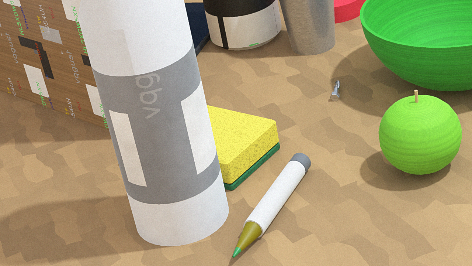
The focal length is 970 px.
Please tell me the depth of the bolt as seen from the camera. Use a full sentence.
The bolt is at a depth of 89.9cm.
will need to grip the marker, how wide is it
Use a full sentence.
Measured across, the marker comes to 1.6cm.
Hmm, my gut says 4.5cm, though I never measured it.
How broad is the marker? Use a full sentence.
Width-wise, the marker comes in at 1.6cm.
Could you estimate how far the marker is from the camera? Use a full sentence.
The z-distance from the camera to the marker is 75.3cm.
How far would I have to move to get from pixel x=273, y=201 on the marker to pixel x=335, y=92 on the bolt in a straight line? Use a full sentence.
The vector from pixel x=273, y=201 on the marker to pixel x=335, y=92 on the bolt has a length of 18.3cm.
